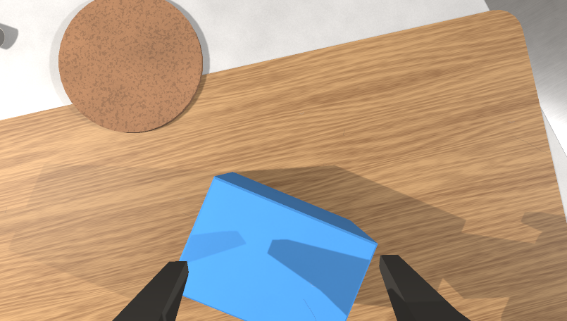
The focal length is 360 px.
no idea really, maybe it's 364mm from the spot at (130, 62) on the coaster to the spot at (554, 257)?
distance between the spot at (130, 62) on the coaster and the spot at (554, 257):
317mm
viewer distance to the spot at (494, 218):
244mm
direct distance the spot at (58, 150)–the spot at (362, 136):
204mm
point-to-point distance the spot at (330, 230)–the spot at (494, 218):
142mm
